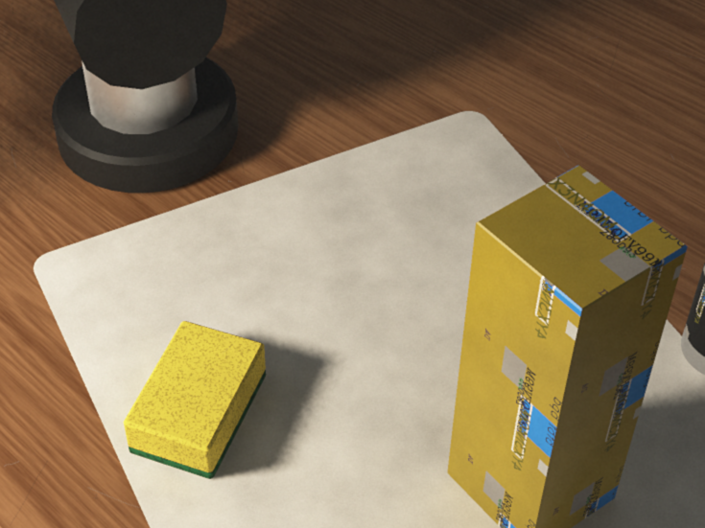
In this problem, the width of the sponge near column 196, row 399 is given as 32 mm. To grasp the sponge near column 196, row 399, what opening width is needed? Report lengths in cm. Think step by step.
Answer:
Actual span: about 3.2 cm (as stated)
There's nothing to calculate: the width is 3.2 cm.
